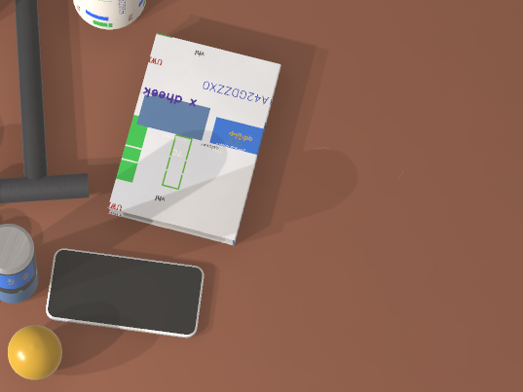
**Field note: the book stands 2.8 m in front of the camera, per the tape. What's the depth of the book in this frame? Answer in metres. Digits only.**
2.8

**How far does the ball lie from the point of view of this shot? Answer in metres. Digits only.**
2.69

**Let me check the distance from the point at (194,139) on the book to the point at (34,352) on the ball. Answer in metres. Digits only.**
0.29

